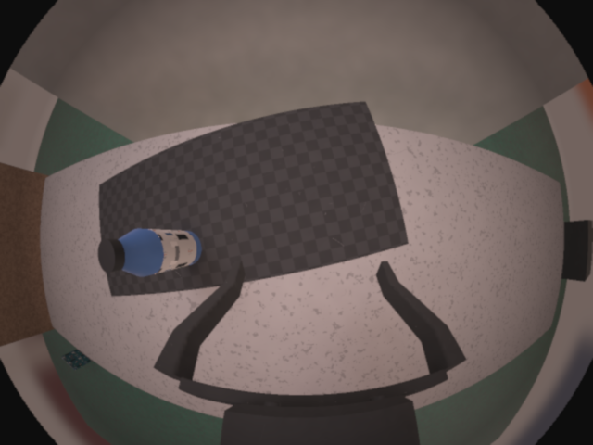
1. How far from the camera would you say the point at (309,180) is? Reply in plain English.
Maybe 27.1 cm.
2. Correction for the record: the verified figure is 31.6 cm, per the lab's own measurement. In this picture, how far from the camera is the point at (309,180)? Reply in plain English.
Using the given value, 31.6 cm.
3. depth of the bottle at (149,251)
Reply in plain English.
The depth is 18.5 cm.
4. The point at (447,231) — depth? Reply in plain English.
30.6 cm.
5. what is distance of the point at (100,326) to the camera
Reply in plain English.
30.7 cm.
